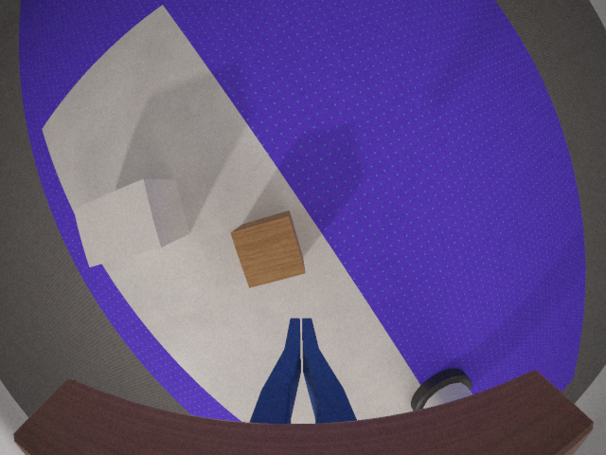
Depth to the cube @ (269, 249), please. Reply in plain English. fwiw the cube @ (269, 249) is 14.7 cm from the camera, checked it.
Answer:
The camera is 14.7 cm from the cube @ (269, 249).
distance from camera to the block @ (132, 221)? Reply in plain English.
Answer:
13 cm.
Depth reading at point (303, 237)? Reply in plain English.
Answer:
The depth is 18.2 cm.
